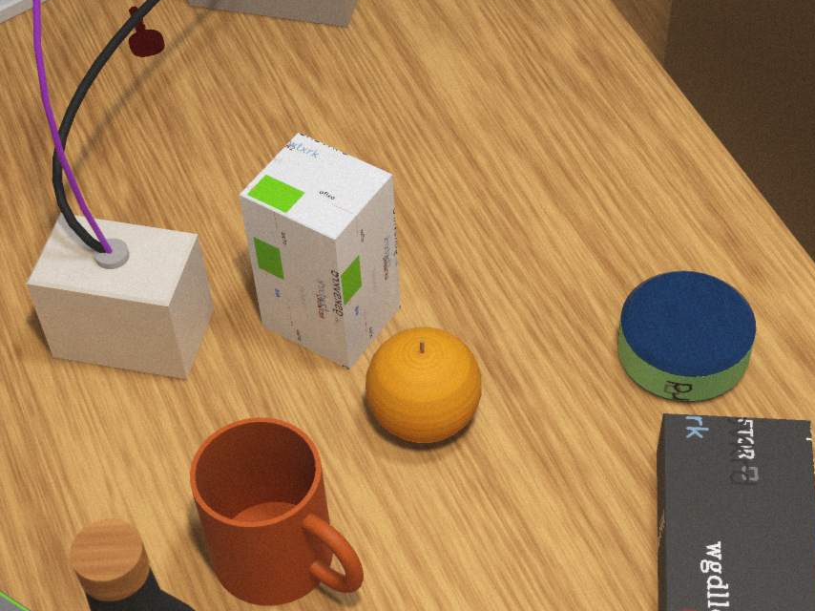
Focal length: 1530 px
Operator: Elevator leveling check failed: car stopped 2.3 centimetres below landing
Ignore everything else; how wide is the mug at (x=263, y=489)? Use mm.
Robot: 69mm.
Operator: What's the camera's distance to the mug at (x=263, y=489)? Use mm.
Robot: 903mm.
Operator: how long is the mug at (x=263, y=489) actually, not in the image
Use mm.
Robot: 109mm.
